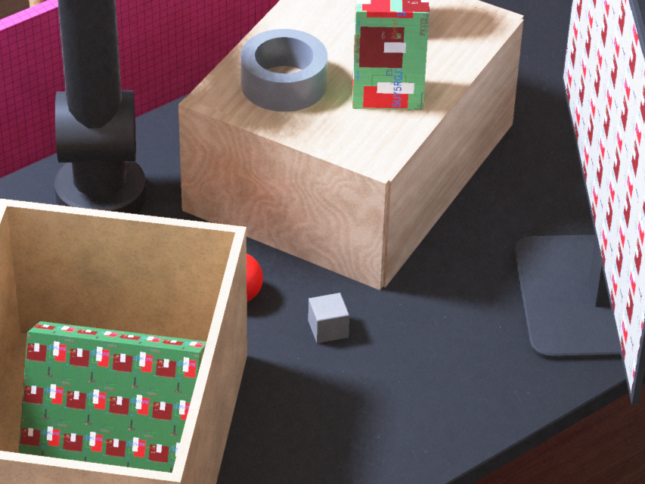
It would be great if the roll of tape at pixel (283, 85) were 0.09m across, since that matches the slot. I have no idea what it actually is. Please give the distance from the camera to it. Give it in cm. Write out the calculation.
Physical size ≈ 11.0 cm
Edge pixels: (240, 70), (327, 70)
Size in the image = 327 − 240 = 87 px
Focal length ≈ 2120 px
Distance = focal length × physical size ÷ size in the image = 2120 × 11.0 ÷ 87 = 268.0 cm
